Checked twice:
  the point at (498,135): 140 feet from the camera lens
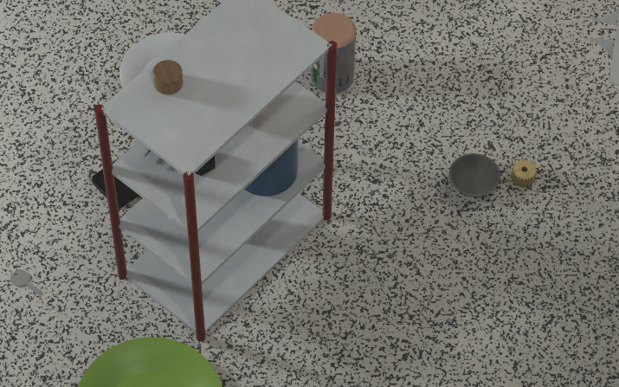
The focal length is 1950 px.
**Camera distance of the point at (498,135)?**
I think there's been a mix-up: it looks like 9.7 feet, not 140 feet.

